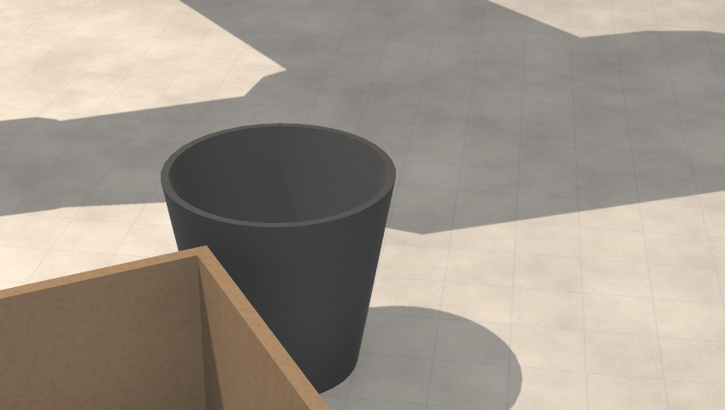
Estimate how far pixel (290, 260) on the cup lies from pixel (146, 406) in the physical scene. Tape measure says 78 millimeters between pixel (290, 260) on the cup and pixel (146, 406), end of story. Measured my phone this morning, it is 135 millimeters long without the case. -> 78 millimeters.
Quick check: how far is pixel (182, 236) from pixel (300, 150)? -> 78 millimeters.
